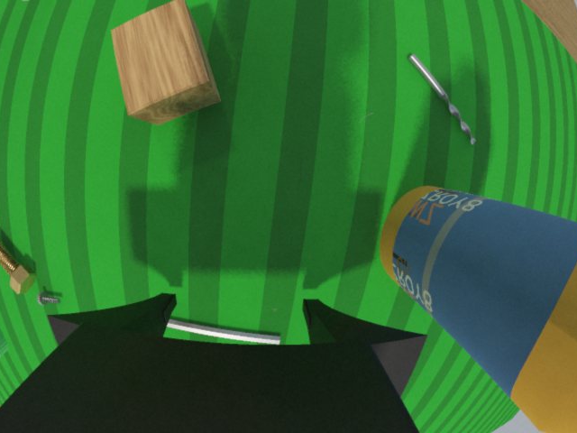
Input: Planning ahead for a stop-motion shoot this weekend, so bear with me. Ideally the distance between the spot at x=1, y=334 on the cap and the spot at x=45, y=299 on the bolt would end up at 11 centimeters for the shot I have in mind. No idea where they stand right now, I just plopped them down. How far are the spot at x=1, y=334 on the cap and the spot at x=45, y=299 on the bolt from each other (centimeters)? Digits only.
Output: 13.4
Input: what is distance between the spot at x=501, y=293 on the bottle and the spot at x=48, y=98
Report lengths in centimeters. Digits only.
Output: 22.3
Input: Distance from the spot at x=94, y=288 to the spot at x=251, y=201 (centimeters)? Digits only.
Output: 11.2
